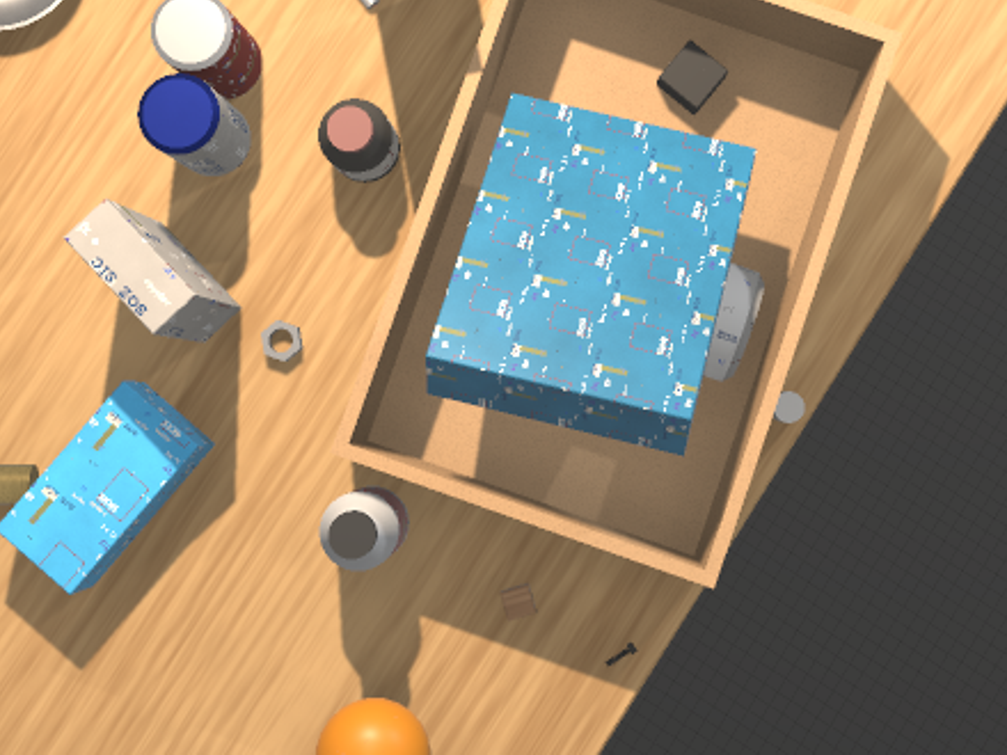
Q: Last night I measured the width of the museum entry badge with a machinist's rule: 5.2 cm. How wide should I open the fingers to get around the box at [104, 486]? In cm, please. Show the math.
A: Distance ≈ 134.8 cm
Edges: (64, 451), (147, 523)
Apparent size = √((147 - 64)² + (523 - 451)²) = 110 px
Focal length ≈ 2010 px
Real size = distance · apparent size / focal length = 134.8 · 110 / 2010 = 7.4 cm
